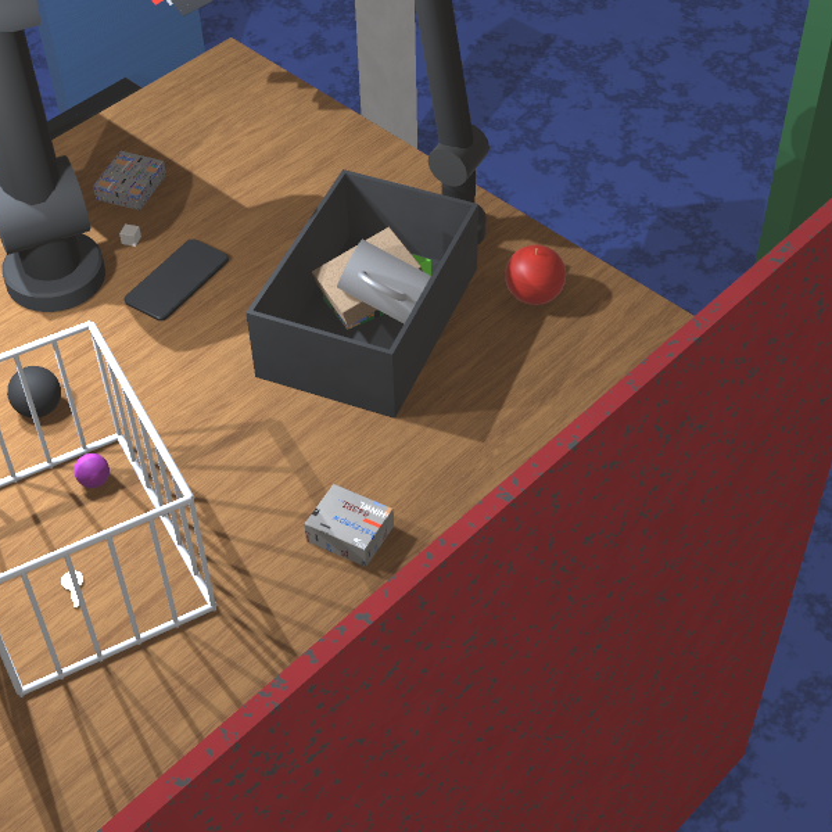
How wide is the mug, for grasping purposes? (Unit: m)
roughly 0.1 metres
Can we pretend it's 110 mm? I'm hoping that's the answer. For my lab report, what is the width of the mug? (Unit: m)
roughly 0.1 metres
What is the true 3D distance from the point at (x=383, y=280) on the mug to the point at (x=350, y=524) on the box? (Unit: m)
roughly 0.33 metres
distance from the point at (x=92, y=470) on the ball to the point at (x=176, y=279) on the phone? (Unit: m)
roughly 0.37 metres
